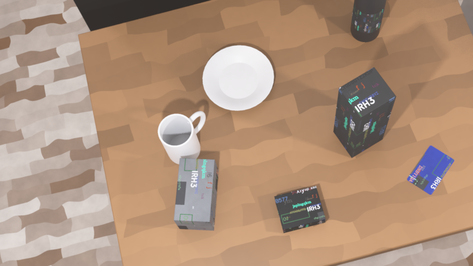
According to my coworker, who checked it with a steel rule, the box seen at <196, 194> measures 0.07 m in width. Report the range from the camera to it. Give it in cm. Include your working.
Actual span ≈ 7.0 cm (given)
Opposite edges: (176, 192), (216, 195)
Span in the image = sqrt((216 - 176)^2 + (195 - 192)^2) = 40 px
Focal length ≈ 740 px
Depth = focal length * actual span / span in the image = 740 * 7.0 / 40 = 129.5 cm
